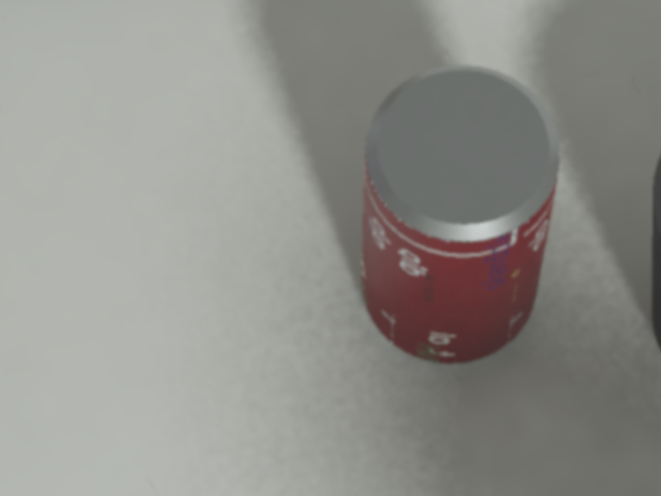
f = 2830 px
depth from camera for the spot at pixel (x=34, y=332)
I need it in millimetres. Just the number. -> 1057
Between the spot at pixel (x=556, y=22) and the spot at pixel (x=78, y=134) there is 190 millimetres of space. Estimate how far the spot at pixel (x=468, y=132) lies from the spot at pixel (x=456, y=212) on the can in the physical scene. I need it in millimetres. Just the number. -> 30
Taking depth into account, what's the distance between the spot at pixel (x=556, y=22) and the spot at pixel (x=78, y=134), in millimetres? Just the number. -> 190
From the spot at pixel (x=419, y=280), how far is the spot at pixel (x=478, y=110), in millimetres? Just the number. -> 65
